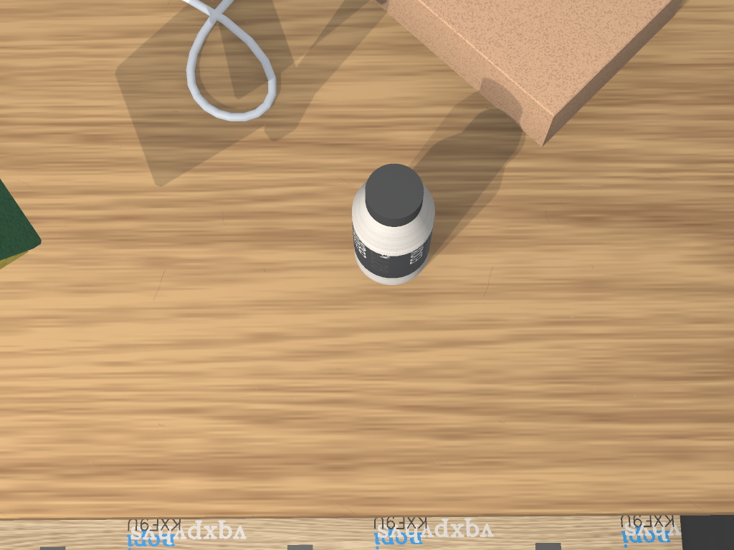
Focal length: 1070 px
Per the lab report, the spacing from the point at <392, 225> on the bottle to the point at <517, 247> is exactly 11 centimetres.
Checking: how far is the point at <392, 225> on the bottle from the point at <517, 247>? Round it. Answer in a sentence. It's 11 centimetres, as stated.
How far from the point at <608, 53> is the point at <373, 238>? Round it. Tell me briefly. Straight line: 17 centimetres.
